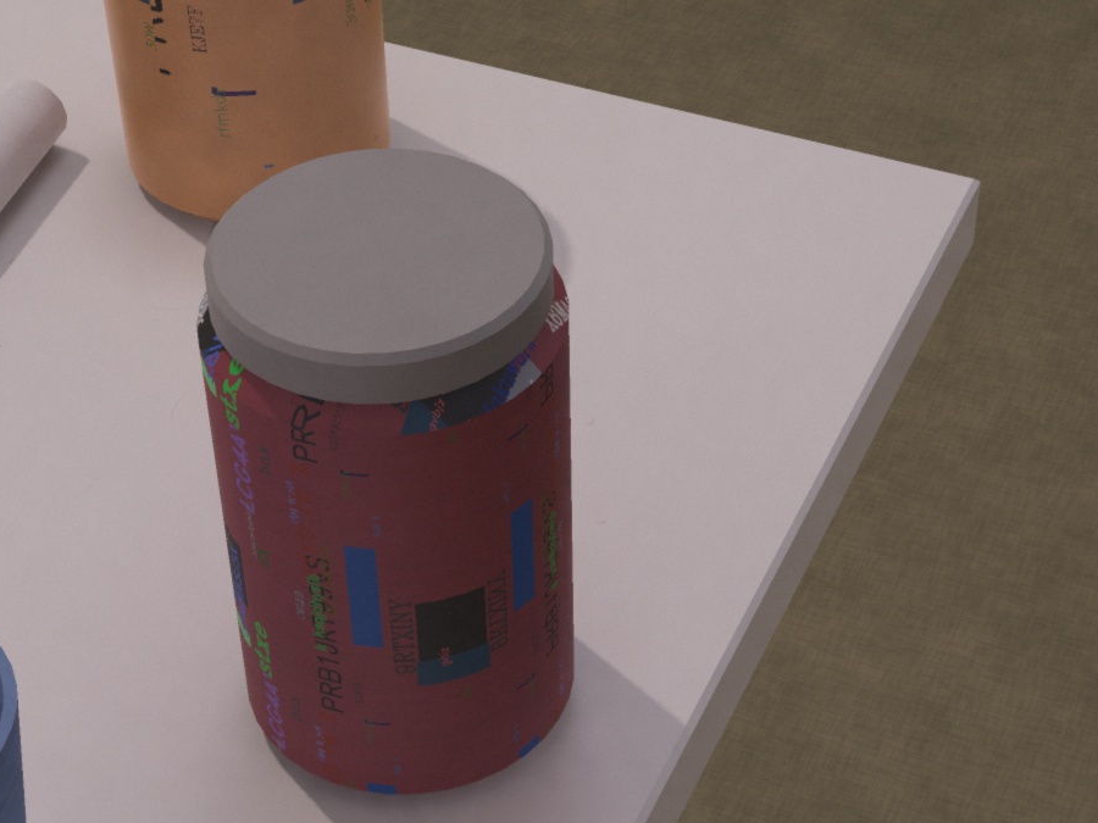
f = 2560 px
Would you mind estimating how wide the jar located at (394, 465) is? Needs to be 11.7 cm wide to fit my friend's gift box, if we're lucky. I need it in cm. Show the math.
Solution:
Depth ≈ 61.6 cm
Endpoints: (217, 473), (570, 468)
Size in pixels = sqrt((570 - 217)^2 + (473 - 468)^2) = 353 px
Actual size = depth * size in pixels / focal length = 61.6 * 353 / 2560 = 8.5 cm
